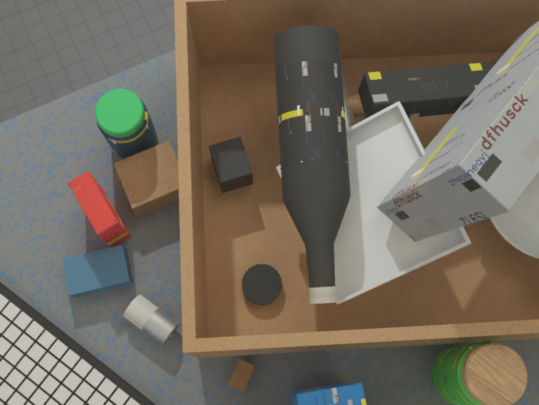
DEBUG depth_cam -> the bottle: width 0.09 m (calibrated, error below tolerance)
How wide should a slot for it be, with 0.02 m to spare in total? 0.11 m.
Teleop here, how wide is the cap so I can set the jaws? 0.06 m.
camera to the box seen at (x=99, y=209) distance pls 0.996 m.
